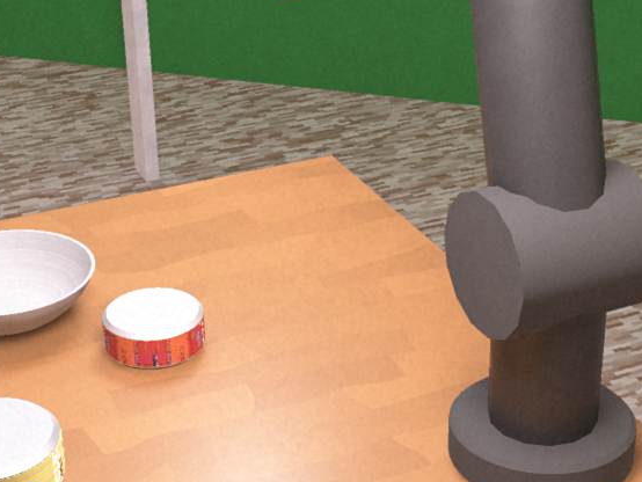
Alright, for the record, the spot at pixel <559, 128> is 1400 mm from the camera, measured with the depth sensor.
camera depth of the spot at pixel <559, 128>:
1400 mm
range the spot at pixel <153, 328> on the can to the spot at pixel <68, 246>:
241 mm
